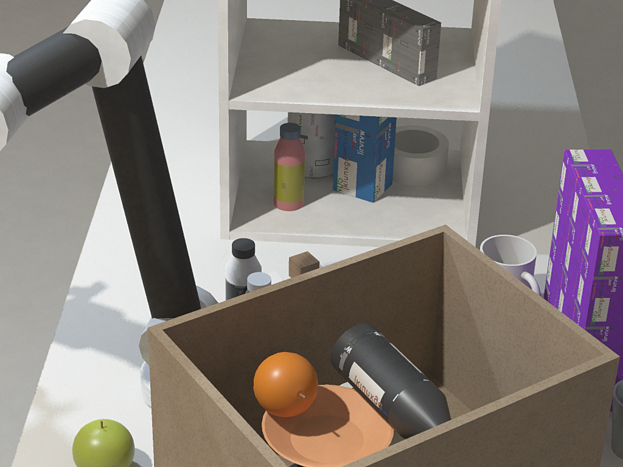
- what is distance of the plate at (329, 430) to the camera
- ~1.53 m
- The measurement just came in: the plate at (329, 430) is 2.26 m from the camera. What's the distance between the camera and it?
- 2.26 m
